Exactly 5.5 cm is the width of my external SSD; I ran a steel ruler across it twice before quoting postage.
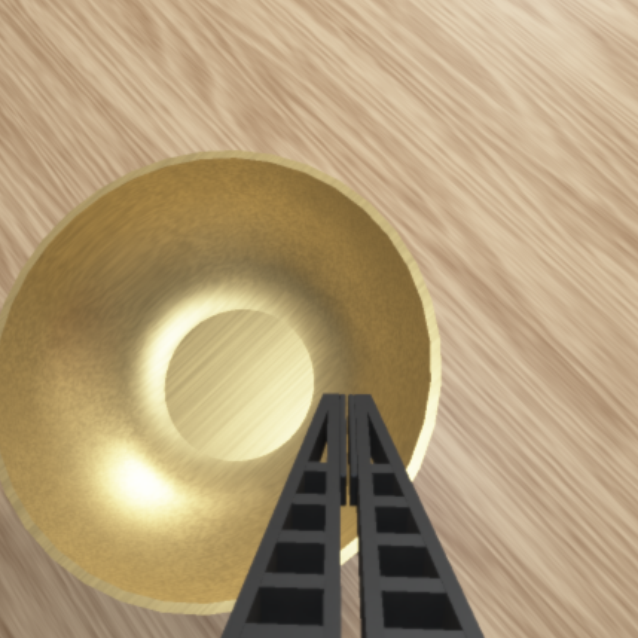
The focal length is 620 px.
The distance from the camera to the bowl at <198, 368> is 24.5 cm.
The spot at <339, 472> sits 12.9 cm from the camera.
